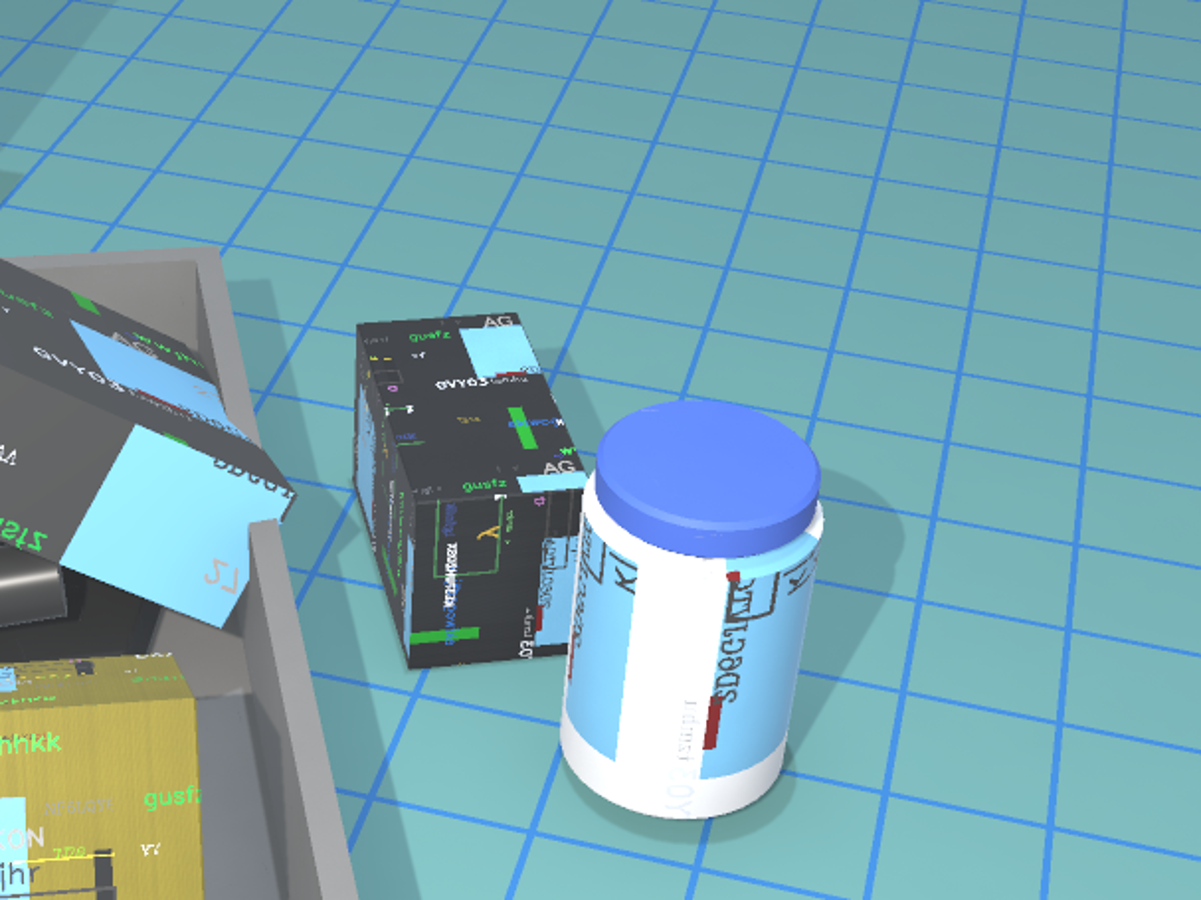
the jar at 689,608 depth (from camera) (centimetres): 78.5
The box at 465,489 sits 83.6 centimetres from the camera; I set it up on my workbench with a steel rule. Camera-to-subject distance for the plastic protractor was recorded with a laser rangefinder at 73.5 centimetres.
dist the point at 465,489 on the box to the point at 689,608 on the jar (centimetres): 11.4
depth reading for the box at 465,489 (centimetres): 83.6
